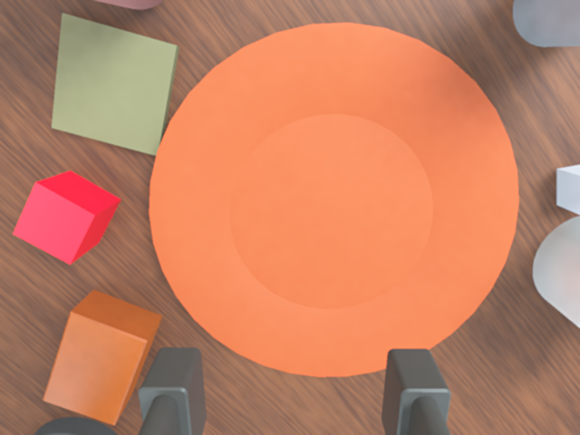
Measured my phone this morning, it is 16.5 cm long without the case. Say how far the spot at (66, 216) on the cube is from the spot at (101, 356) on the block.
10.3 cm.
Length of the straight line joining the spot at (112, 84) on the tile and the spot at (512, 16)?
25 cm.
